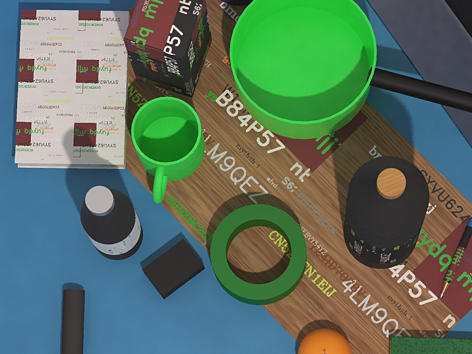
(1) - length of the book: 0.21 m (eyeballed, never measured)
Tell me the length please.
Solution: 0.19 m
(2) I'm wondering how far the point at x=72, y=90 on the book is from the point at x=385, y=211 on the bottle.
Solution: 0.47 m
